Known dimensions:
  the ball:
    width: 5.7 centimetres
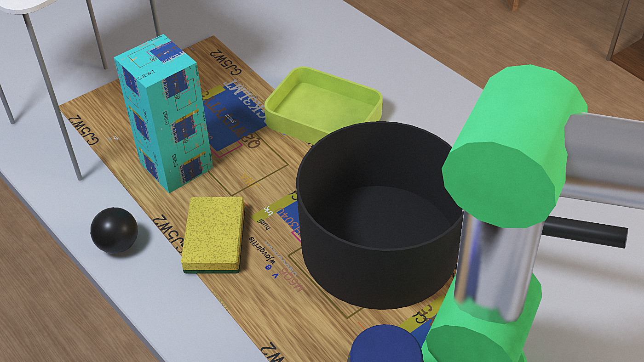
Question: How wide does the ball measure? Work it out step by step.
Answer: Physical span = 5.7 cm, as given
No estimate is needed, so the answer is 5.7 cm.
